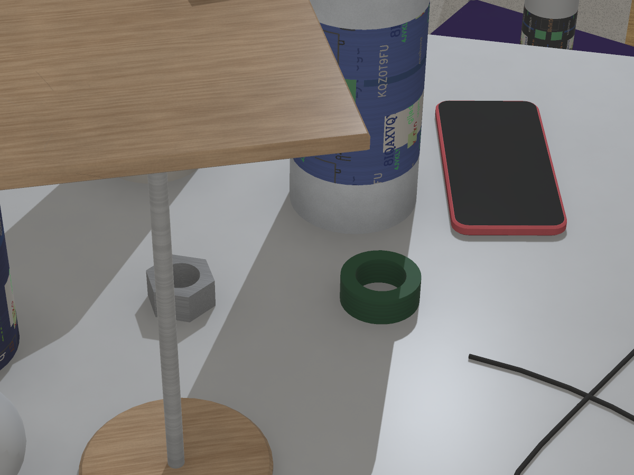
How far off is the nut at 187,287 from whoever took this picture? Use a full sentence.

The distance from the camera to the nut at 187,287 is 34.7 in.

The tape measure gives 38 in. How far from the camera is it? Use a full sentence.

Along the camera's viewing axis, the nut at 187,287 is 38 in out.

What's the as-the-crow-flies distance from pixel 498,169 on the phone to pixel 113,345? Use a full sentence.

From pixel 498,169 on the phone to pixel 113,345 it is 13.3 in.

